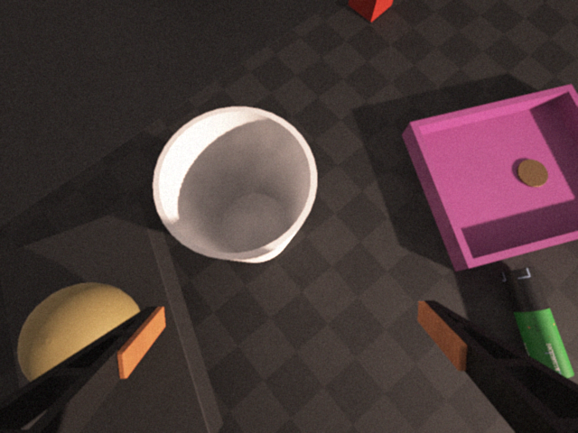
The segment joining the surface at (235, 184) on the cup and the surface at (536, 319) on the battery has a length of 22.2 cm.
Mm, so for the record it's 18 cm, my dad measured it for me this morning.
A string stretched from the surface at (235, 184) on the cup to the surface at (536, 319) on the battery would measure 18 cm.
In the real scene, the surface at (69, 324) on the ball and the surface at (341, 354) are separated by 13.4 cm, point to point.
